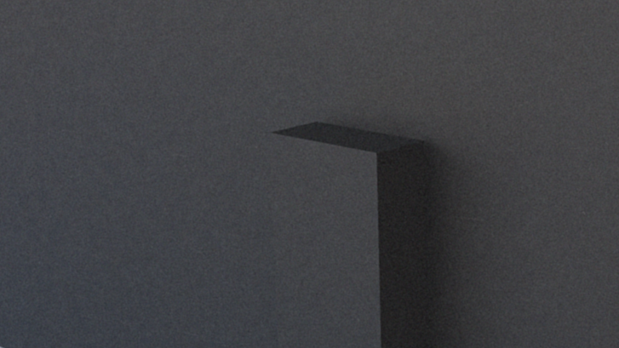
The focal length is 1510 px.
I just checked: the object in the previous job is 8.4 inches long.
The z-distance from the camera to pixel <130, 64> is 26 inches.
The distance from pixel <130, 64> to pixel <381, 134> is 6 inches.
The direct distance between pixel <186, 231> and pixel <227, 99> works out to 3 inches.
